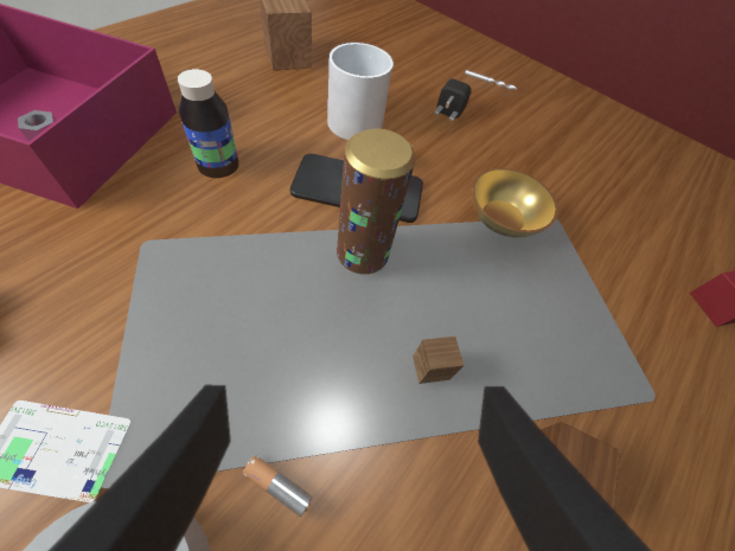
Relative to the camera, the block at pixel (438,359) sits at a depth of 0.297 m.
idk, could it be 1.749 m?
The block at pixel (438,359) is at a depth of 0.297 m.
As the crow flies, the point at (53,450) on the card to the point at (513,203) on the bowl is 0.479 m.
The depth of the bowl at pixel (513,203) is 0.446 m.
